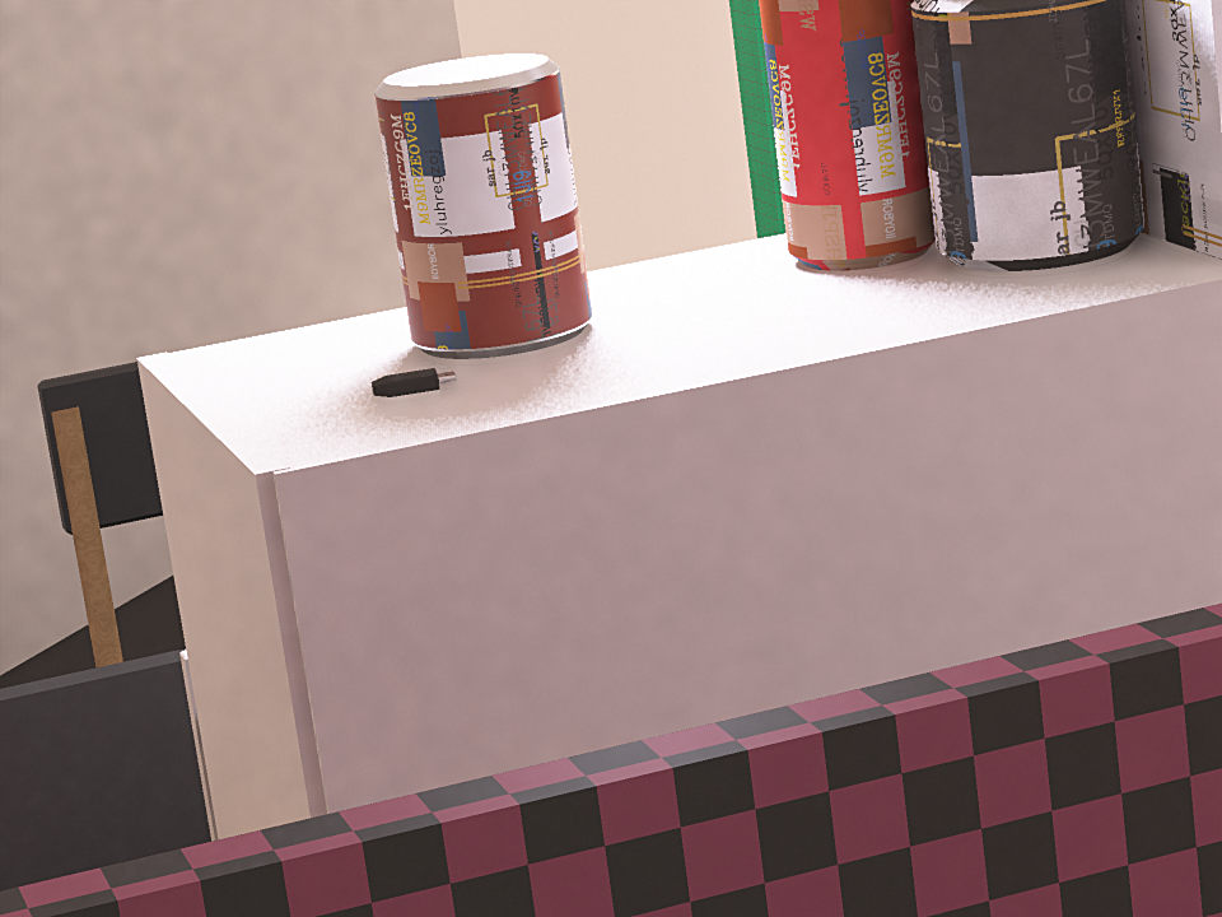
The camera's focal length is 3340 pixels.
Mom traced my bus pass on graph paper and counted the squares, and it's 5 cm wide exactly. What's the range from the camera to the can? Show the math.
Physical size ≈ 7.3 cm
Edge pixels: (394, 220), (575, 194)
Apparent size = sqrt((575 - 394)^2 + (220 - 194)^2) = 183 px
Distance from the camera = focal length * physical size / apparent size = 3340 * 7.3 / 183 = 133.2 cm
